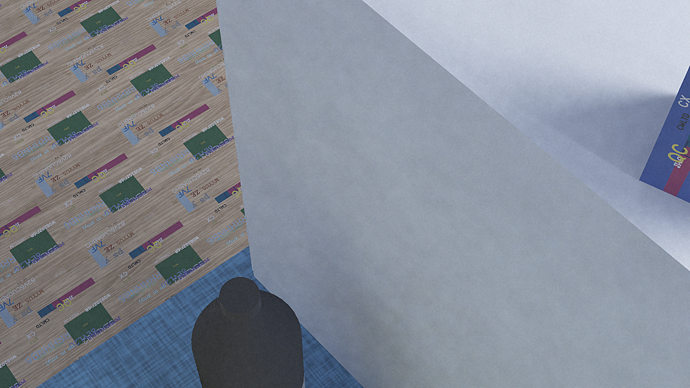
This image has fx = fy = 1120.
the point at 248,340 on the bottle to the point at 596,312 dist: 29.4 cm
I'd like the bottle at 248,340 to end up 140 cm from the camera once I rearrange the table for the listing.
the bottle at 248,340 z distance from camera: 84.4 cm
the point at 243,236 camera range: 205.1 cm
